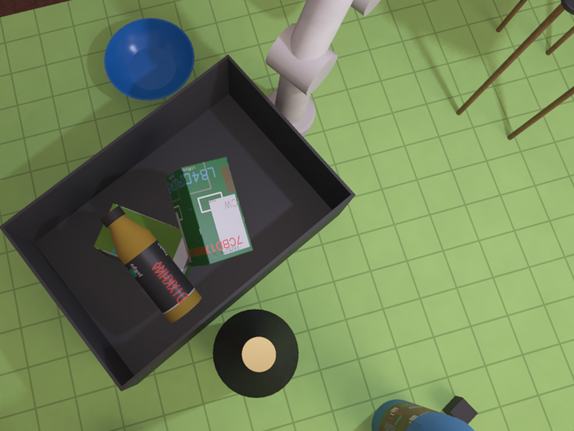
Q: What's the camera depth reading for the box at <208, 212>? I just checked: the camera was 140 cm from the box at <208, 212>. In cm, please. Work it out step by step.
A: Distance ≈ 140.0 cm, as given
There's nothing to calculate: the depth is 140.0 cm.
